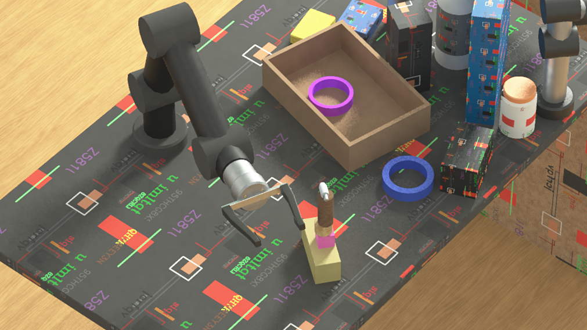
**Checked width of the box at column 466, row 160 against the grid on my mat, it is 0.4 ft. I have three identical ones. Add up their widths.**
1.2 ft

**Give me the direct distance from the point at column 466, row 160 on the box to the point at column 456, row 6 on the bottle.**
around 1.5 ft

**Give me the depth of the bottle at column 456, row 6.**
around 24.3 ft

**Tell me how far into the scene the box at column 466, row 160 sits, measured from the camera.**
around 23.6 ft

